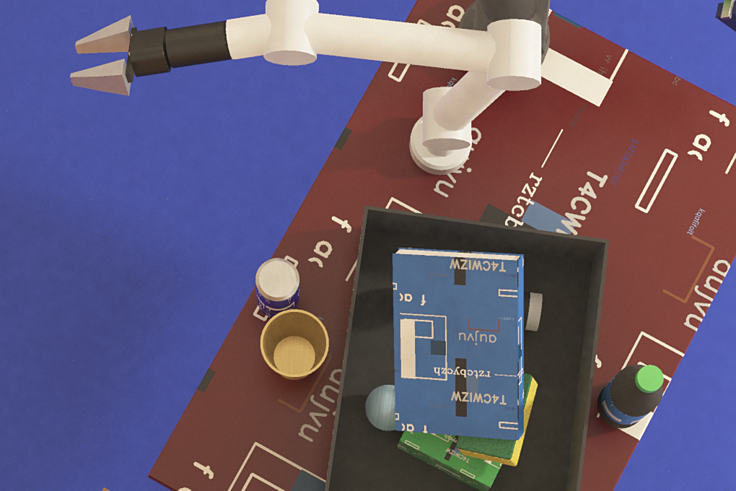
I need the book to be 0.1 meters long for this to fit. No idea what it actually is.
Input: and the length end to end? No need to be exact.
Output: 0.2 meters.
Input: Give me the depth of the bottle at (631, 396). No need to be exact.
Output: 2.6 meters.
